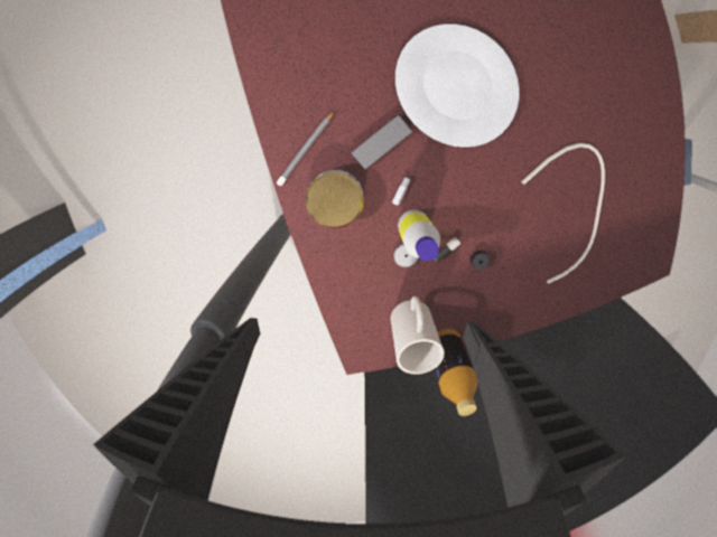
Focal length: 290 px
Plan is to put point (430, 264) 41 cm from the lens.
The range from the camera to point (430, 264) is 50 cm.
